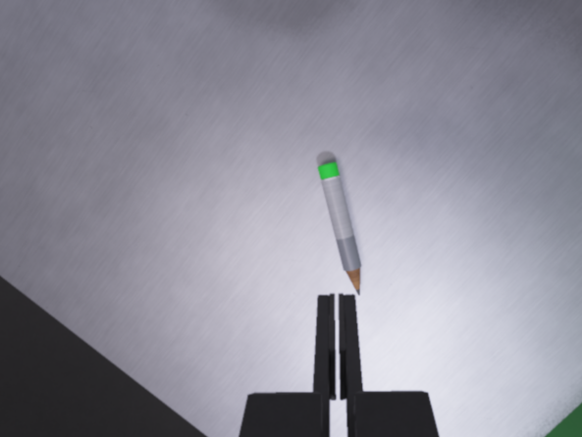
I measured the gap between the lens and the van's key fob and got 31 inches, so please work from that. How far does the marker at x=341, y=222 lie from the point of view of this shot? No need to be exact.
About 12 inches.
